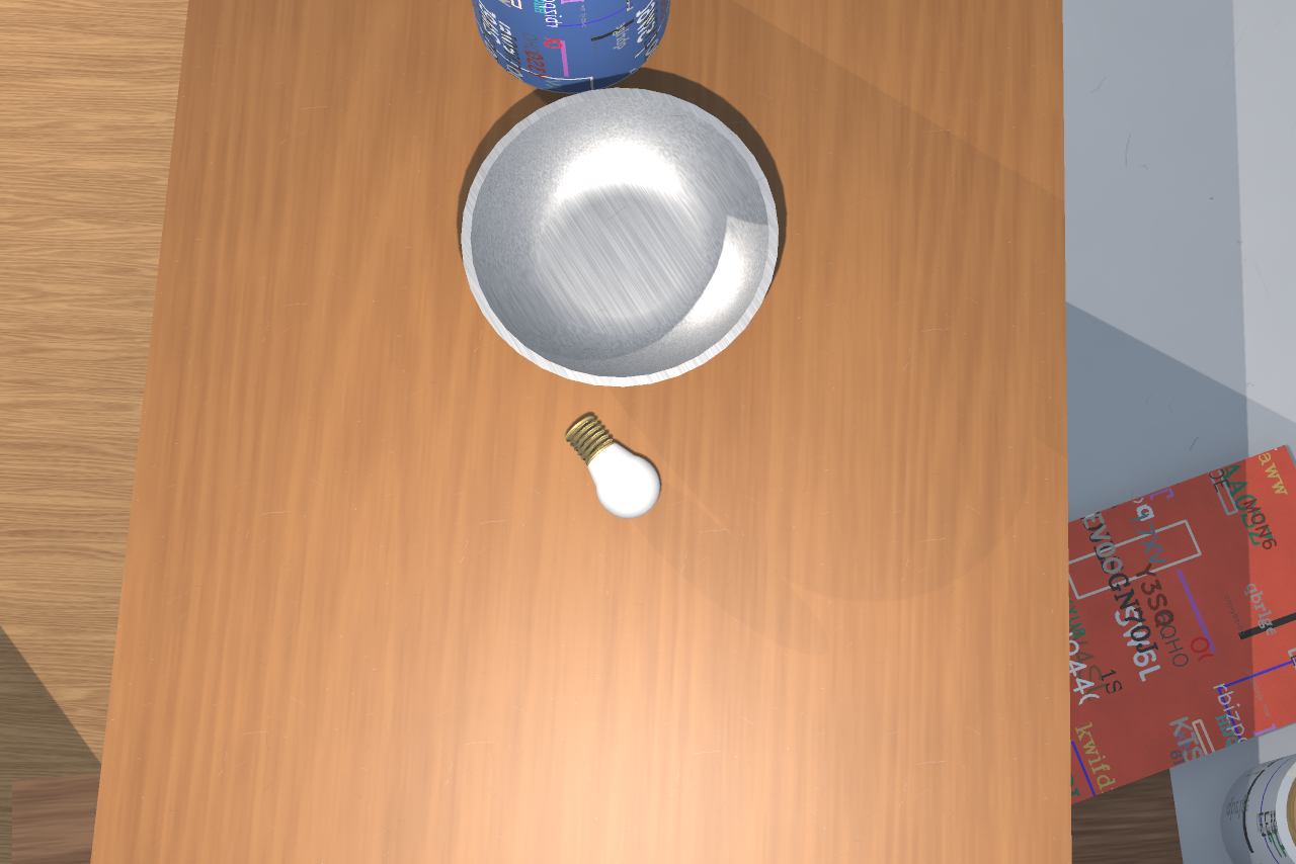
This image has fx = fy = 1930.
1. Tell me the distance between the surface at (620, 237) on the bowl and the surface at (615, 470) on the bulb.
Close to 0.083 m.
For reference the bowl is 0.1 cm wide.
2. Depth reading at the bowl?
Approximately 0.63 m.
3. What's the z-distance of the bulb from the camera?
About 0.595 m.
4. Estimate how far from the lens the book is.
Estimated at 0.992 m.
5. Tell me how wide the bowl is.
Roughly 0.1 m. The 0.1 cm figure must have the wrong number or unit.
